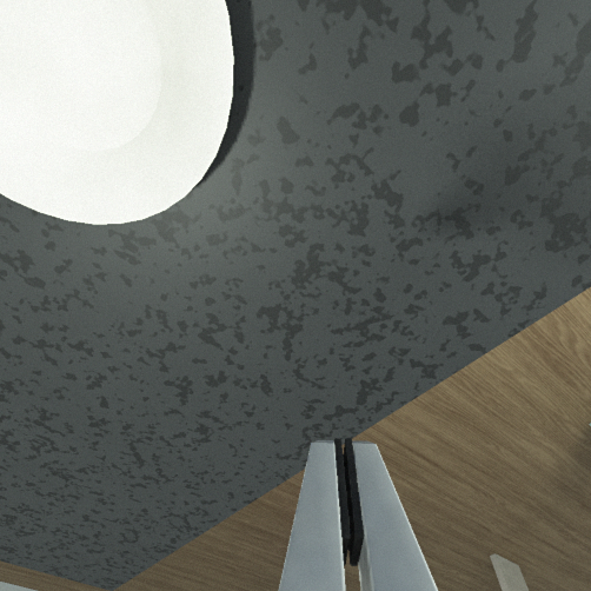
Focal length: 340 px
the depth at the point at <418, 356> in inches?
~8.9 inches
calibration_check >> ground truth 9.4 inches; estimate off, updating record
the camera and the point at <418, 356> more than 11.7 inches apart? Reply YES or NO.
NO
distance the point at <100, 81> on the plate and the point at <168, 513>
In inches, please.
~16.4 inches
